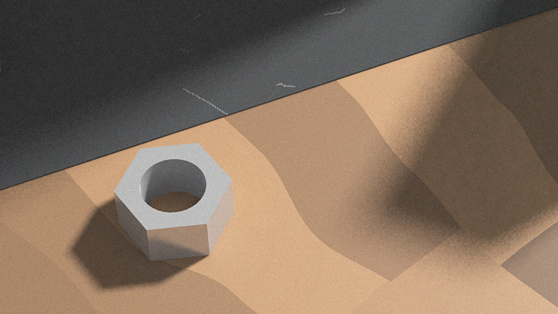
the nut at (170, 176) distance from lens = 504mm
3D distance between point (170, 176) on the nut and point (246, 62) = 60mm
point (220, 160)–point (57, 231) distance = 59mm
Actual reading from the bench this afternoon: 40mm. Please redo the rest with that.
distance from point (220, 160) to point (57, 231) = 40mm
